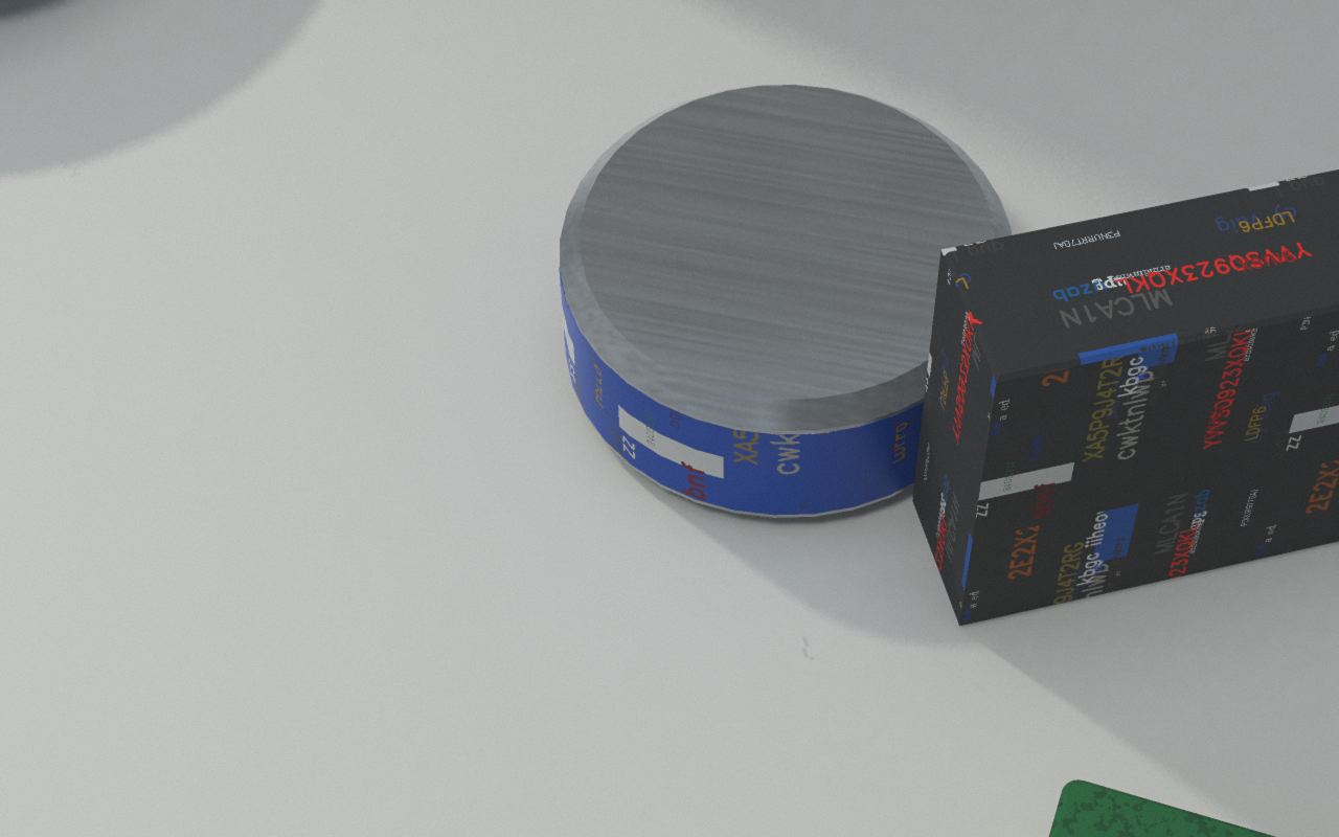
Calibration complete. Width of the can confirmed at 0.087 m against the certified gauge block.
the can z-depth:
0.524 m
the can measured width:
0.087 m
